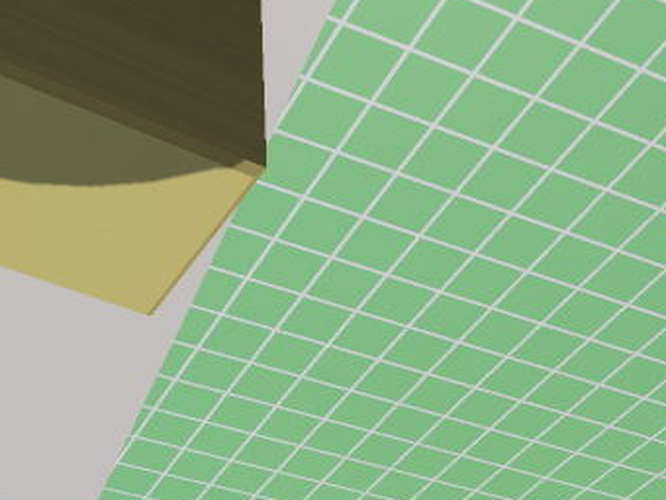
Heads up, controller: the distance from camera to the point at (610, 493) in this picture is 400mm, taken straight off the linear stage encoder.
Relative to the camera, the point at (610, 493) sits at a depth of 400mm.
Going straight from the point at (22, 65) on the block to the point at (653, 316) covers 220mm.
